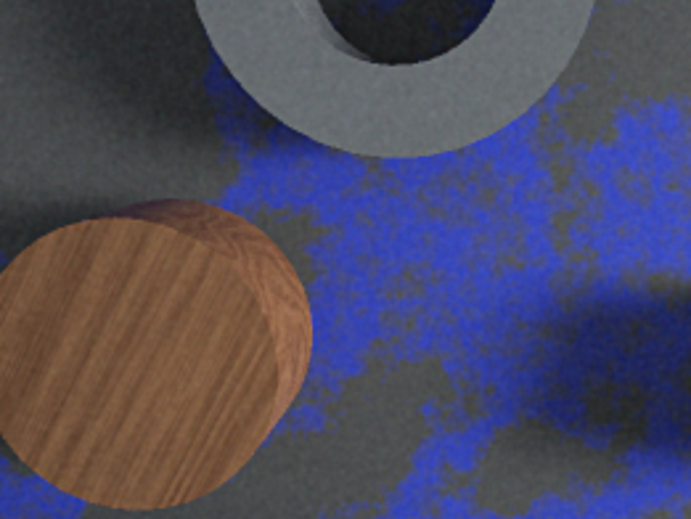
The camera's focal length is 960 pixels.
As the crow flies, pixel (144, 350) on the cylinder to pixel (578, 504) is 3 in.
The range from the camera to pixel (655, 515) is 6.4 in.
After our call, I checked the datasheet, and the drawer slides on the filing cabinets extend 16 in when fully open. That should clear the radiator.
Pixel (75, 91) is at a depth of 6.6 in.
